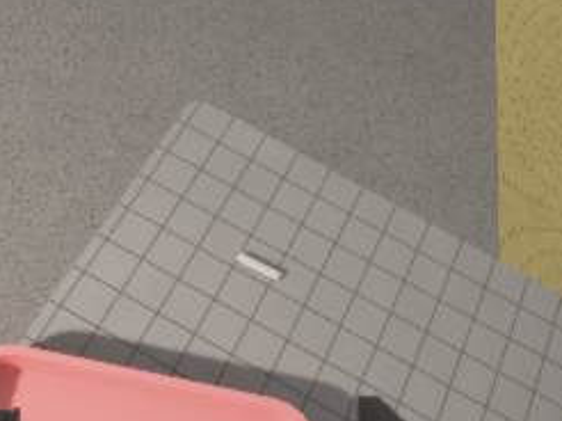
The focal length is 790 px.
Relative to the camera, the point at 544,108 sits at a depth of 1.58 m.
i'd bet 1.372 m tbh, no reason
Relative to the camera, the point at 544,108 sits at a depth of 1.58 m.
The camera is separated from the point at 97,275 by 0.508 m.
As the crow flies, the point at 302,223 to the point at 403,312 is 0.092 m.
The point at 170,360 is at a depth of 0.495 m.
